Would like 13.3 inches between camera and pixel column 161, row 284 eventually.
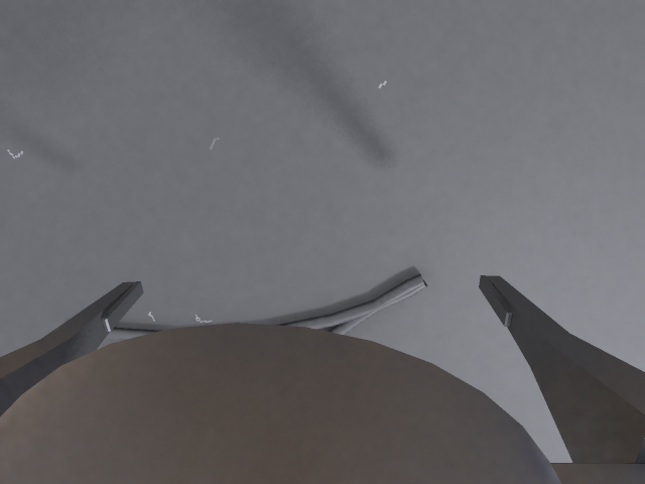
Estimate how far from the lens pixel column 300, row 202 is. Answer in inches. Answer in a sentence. The z-distance from the camera to pixel column 300, row 202 is 5.9 inches.
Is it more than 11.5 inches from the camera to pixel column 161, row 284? No
